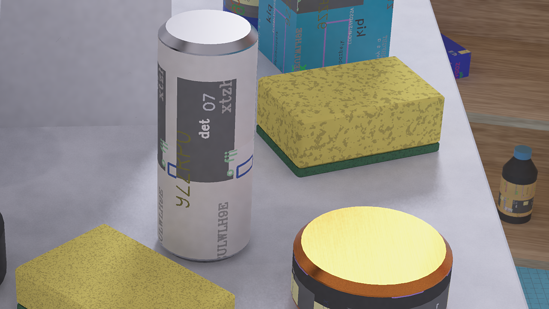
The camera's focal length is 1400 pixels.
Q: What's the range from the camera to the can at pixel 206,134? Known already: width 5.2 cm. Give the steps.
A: Actual span ≈ 5.2 cm (as stated)
Opposite edges: (157, 135), (254, 136)
Span in pixels = √((254 - 157)² + (136 - 135)²) = 97 px
Depth = focal length · actual span / span in pixels = 1400 · 5.2 / 97 = 75.1 cm
